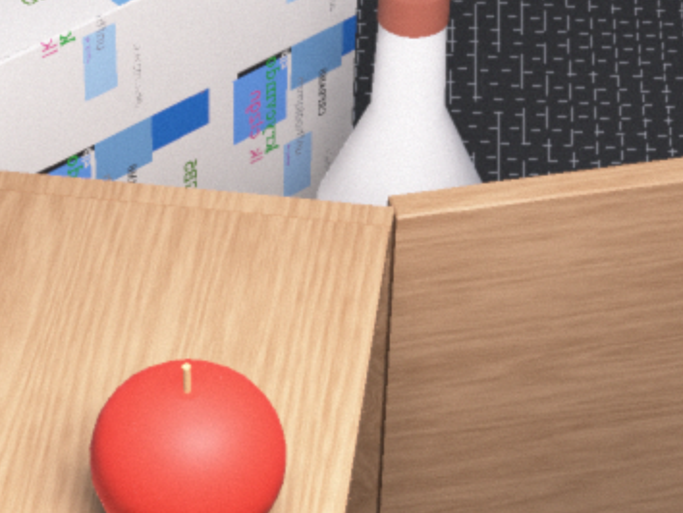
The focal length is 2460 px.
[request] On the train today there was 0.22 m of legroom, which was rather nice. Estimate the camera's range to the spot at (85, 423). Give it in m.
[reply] Roughly 0.837 m.
